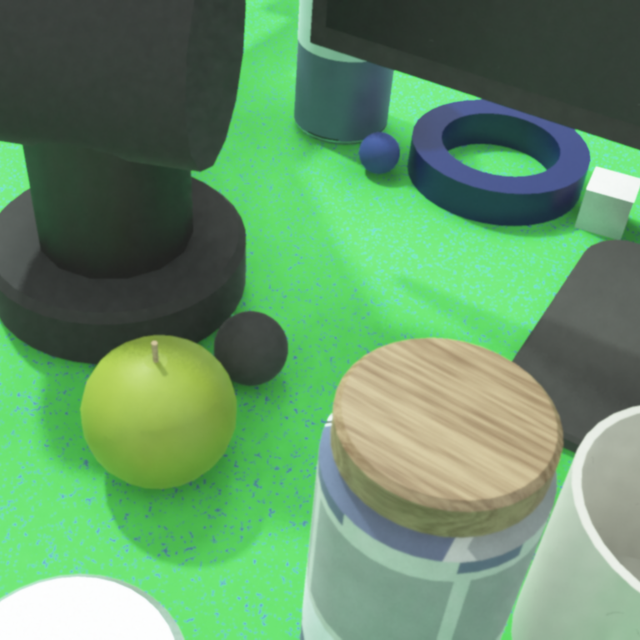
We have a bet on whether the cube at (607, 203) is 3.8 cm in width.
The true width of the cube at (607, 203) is 2.8 cm.
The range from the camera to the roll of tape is 54.3 cm.
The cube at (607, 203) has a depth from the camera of 54.1 cm.
